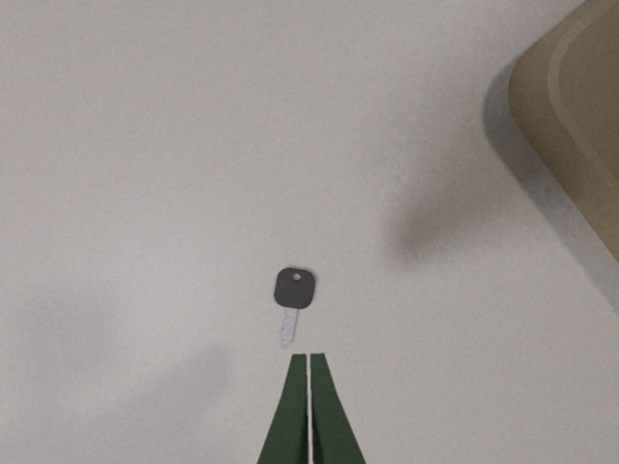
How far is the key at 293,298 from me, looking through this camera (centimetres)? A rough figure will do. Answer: 23
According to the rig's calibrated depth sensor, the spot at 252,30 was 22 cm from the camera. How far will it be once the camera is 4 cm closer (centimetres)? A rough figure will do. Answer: 18
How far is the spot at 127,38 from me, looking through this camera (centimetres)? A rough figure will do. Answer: 22
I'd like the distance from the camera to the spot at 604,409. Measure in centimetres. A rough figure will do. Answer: 25
